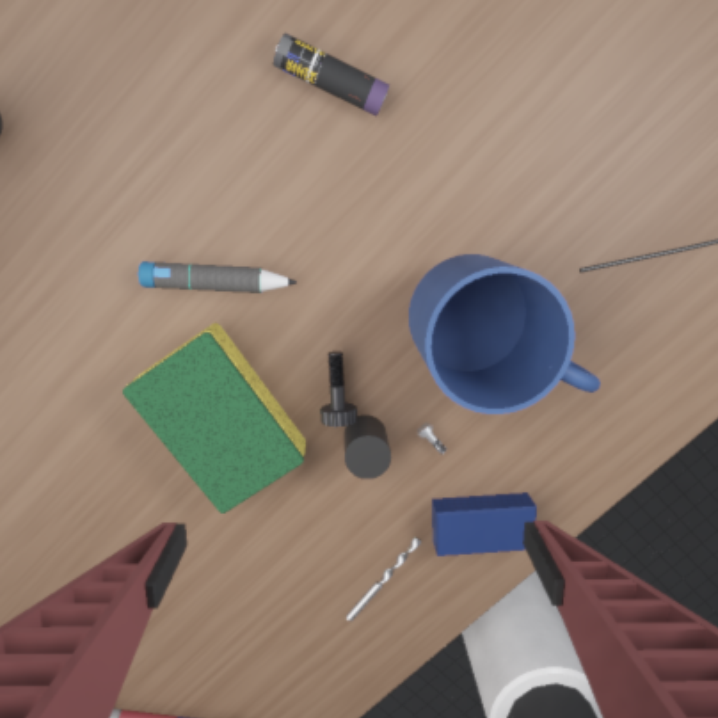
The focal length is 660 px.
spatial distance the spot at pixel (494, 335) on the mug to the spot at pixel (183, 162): 220 mm
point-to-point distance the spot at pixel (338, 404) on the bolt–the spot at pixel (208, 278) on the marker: 112 mm
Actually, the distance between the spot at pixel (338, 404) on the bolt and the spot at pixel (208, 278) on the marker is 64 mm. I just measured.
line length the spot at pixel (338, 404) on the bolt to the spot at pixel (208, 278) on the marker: 64 mm
